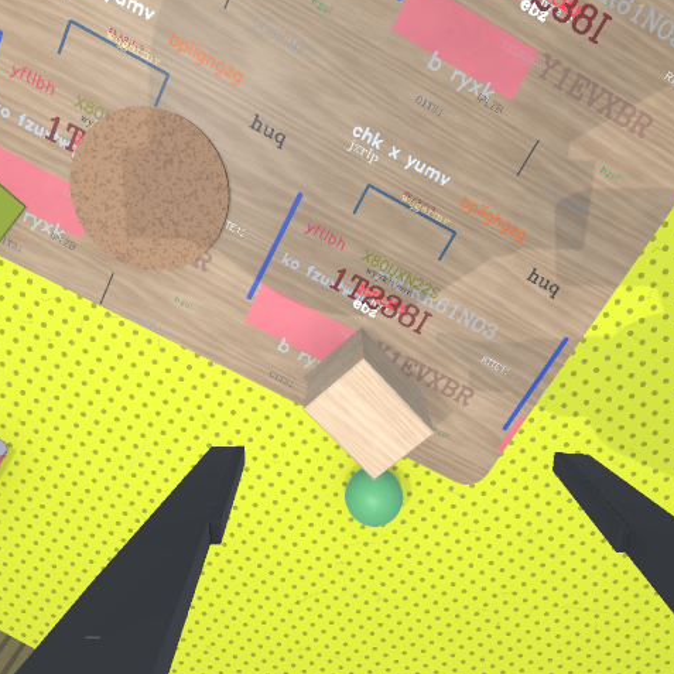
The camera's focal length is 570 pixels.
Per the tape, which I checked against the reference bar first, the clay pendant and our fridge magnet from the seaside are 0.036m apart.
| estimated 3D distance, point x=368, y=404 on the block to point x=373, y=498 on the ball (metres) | 0.083 |
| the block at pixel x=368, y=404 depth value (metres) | 0.327 |
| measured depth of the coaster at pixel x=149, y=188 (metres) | 0.351 |
